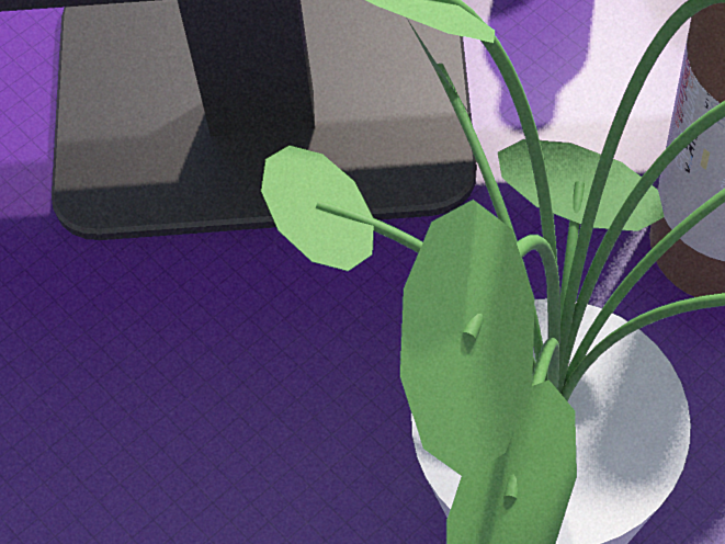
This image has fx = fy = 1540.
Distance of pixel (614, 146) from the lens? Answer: 17.7 inches
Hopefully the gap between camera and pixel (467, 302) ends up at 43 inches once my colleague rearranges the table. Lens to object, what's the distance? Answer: 15.2 inches
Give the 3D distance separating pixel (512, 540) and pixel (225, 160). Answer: 16.5 inches
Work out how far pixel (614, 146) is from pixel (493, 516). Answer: 4.4 inches
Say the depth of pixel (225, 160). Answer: 31.7 inches
